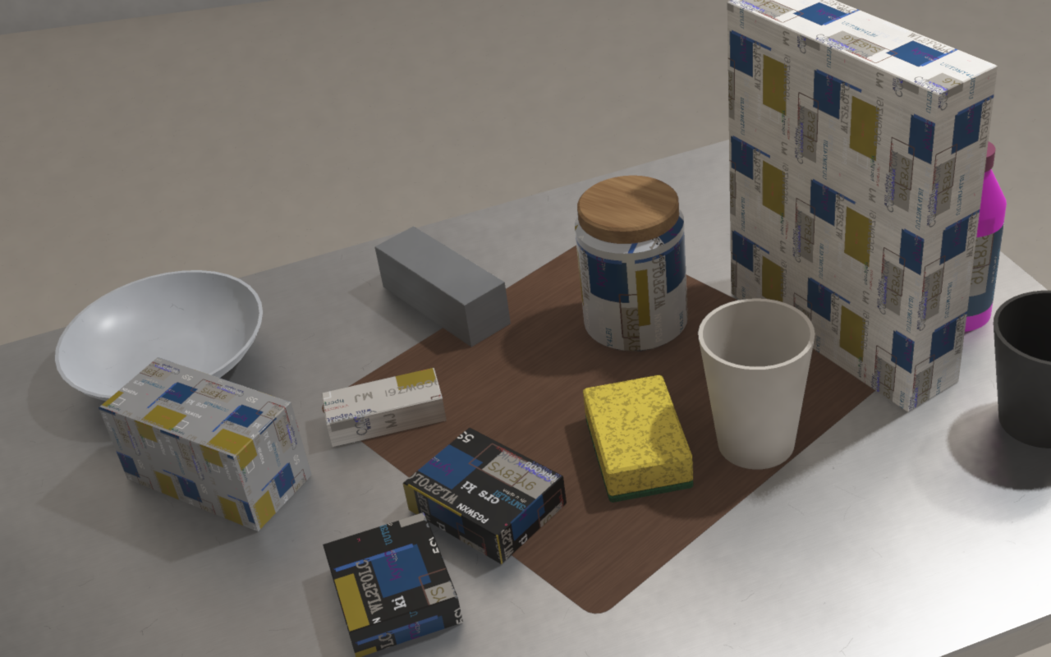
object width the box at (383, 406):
1.7 inches
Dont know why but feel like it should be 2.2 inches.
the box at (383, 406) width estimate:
1.7 inches
